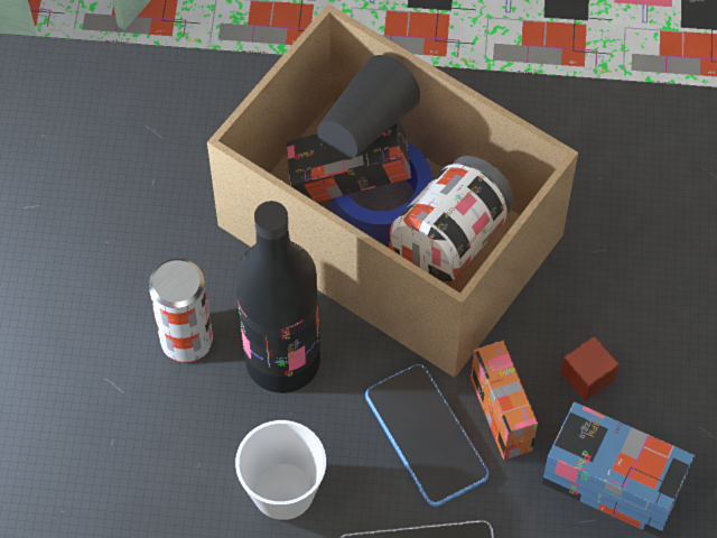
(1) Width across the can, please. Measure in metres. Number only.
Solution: 0.05
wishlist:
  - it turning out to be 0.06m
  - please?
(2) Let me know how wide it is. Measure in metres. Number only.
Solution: 0.05
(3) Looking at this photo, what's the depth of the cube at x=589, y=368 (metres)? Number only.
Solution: 2
